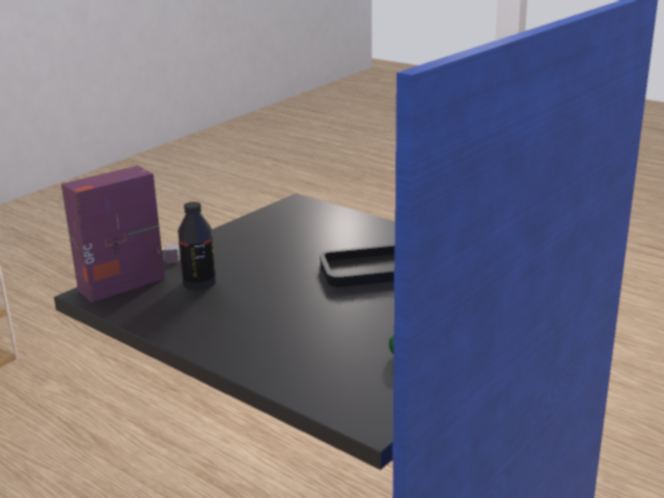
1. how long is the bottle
0.5 feet
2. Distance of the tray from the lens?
5.3 feet
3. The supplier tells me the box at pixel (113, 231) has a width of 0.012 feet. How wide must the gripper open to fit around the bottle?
0.2 feet
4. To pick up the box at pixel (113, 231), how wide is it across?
That 0.012 feet doesn't fit this picture. I'd estimate 0.5 feet.
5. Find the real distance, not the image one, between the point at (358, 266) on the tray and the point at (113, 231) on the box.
1.5 feet
